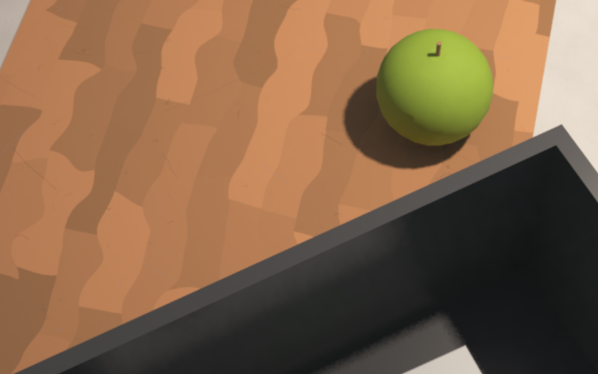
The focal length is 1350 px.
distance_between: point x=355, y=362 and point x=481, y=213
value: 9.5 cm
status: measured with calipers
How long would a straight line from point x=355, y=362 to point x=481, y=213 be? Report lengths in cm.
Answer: 9.5
